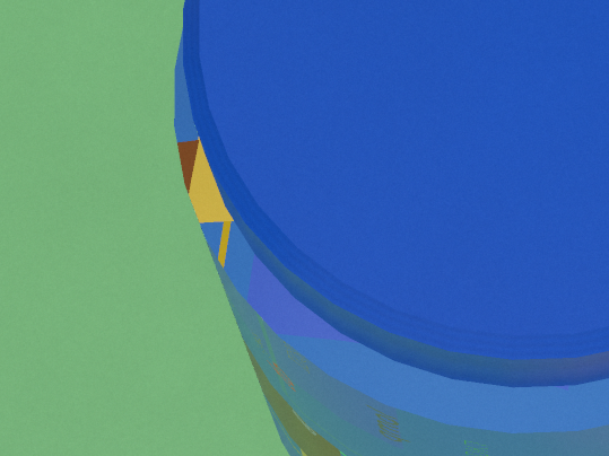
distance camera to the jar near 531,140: 27 cm
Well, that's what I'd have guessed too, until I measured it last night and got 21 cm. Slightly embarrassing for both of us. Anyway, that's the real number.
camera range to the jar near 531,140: 21 cm
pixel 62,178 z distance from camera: 32 cm
